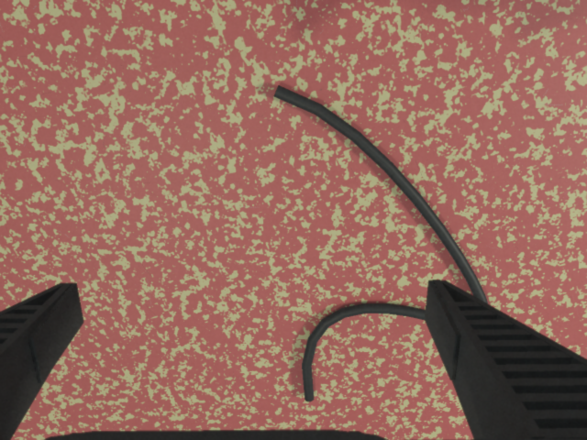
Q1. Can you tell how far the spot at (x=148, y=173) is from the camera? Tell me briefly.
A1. The spot at (x=148, y=173) sits about 279 mm away.

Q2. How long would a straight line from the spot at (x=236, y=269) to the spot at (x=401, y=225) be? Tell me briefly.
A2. That's roughly 97 mm.

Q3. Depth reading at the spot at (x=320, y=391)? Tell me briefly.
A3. 335 mm, roughly.

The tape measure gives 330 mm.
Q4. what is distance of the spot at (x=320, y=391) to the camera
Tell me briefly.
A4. The depth is 330 mm.

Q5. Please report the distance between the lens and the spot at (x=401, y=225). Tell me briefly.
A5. The depth is 286 mm.

